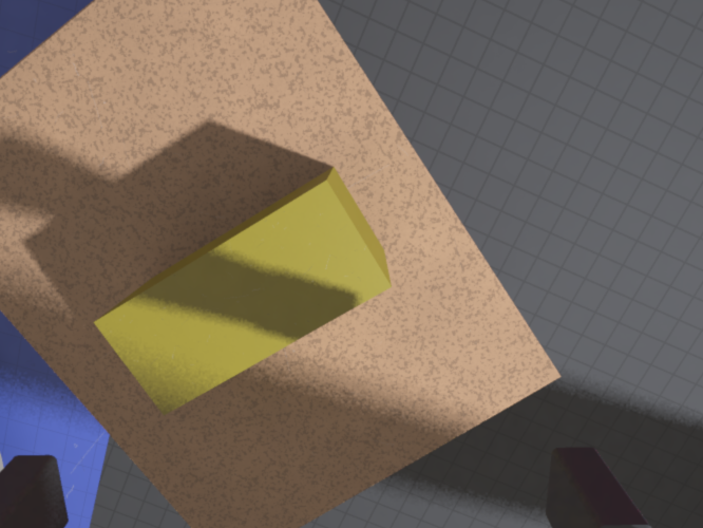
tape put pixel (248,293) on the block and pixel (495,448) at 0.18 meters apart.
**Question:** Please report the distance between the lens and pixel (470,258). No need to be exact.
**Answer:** 0.16 meters.

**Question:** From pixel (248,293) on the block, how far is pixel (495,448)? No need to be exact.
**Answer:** 0.18 meters.

